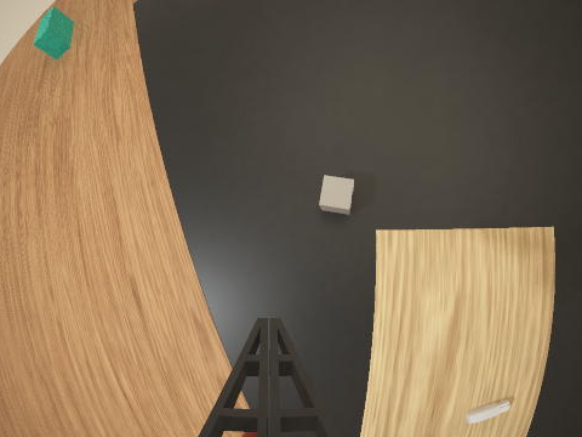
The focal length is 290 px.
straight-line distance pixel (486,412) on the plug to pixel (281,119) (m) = 0.401
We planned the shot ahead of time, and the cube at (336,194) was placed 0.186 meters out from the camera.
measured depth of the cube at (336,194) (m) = 0.186
